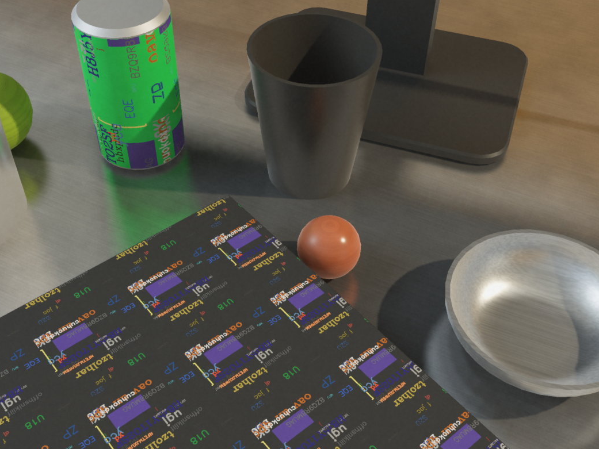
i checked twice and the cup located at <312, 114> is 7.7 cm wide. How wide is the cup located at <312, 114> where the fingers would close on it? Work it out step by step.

Actual size ~ 7.7 cm (from the question)
Answer: 7.7 cm
